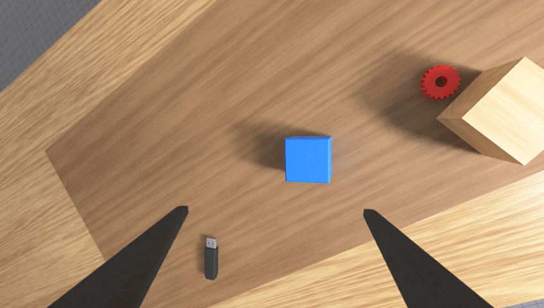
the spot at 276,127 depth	278 mm
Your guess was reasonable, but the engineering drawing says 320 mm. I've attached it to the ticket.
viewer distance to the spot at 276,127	320 mm
